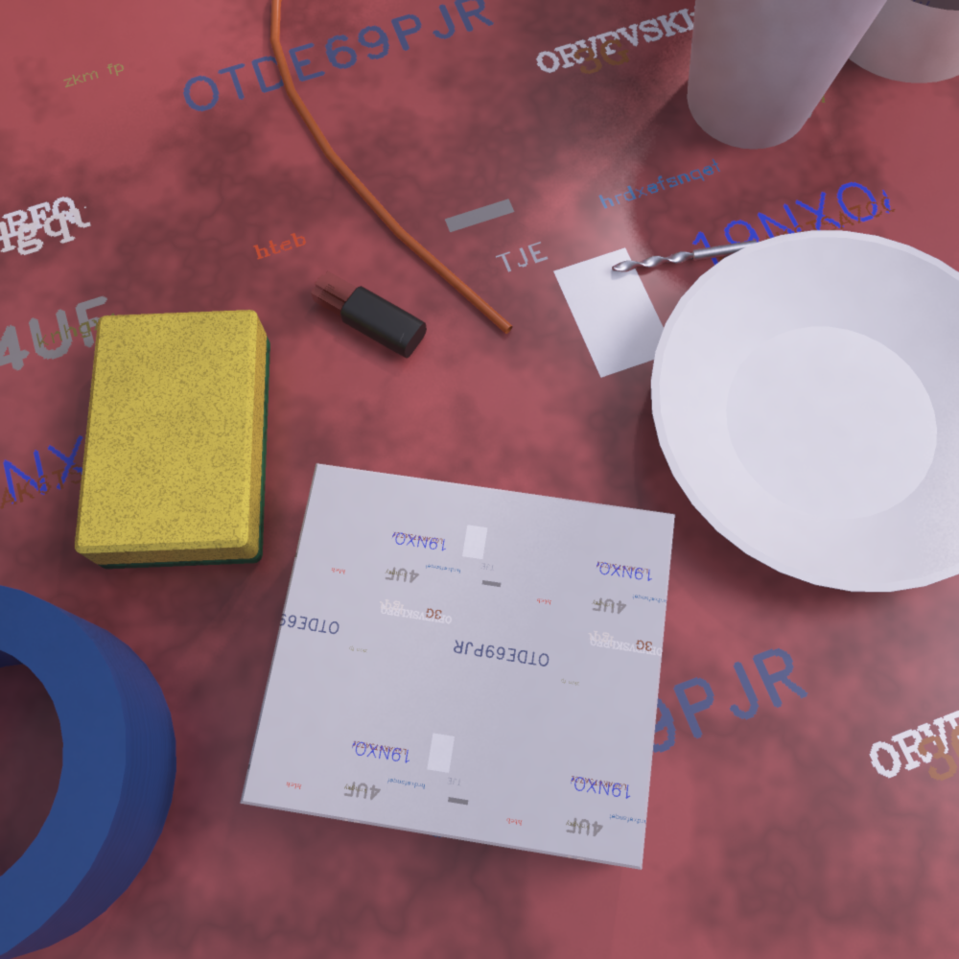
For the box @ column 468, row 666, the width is 4.6 inches.
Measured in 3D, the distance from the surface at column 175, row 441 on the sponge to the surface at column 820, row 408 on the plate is 9.3 inches.
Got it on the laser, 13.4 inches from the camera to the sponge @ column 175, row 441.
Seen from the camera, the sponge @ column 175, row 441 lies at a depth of 13.4 inches.
